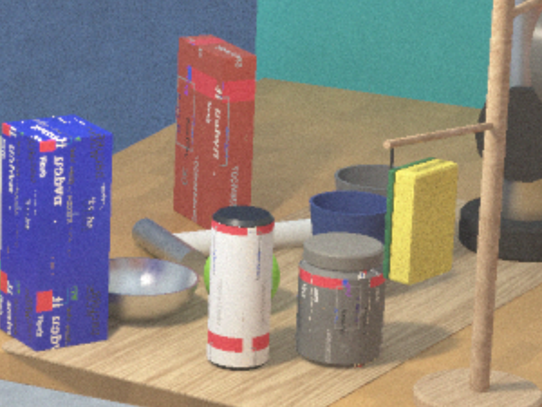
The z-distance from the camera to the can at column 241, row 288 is 2.4 metres.
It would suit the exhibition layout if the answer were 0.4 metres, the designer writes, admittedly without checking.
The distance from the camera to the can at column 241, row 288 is 2.4 metres.
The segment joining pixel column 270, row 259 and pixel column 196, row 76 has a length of 0.4 metres.
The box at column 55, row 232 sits 2.5 metres from the camera.
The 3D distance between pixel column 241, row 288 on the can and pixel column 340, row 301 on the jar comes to 0.1 metres.
